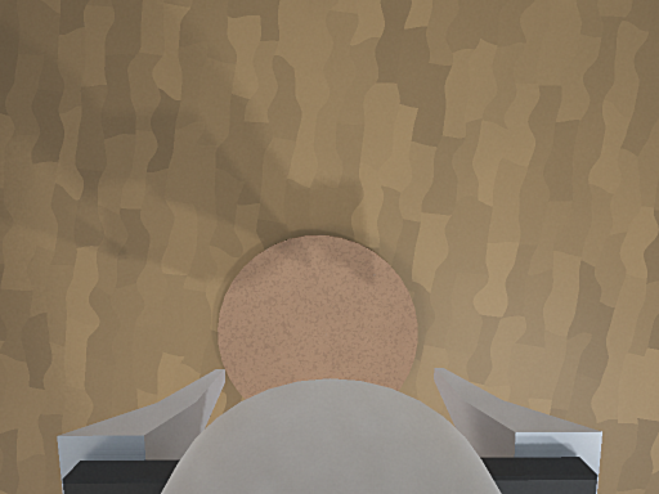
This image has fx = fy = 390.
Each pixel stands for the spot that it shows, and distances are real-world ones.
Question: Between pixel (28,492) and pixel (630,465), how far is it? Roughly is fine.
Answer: 31 cm

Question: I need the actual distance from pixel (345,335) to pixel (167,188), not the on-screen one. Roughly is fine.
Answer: 11 cm

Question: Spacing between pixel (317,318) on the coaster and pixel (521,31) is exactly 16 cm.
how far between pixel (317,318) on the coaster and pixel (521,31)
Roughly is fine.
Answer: 16 cm

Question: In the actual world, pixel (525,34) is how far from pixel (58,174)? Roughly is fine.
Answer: 22 cm

